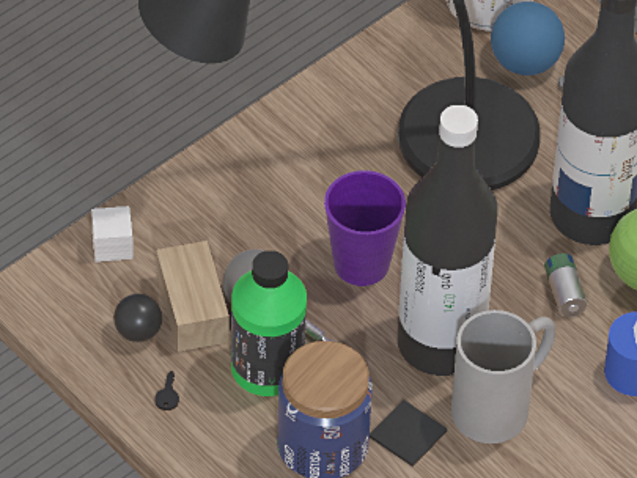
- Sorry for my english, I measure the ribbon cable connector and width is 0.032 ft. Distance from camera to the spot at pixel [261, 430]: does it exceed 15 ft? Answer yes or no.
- no
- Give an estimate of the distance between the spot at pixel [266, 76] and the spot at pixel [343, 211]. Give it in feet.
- around 5 ft
